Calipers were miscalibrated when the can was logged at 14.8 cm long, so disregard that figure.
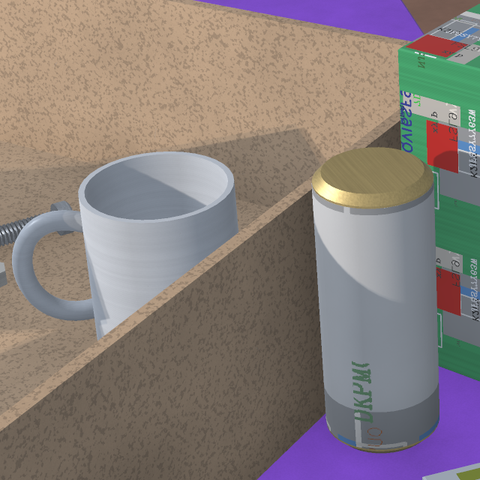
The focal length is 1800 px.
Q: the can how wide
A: Around 5.2 cm across.
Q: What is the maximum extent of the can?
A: My estimate is 14 cm.
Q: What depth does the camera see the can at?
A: Close to 77.9 cm.
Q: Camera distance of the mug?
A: 84.5 cm, roughly.
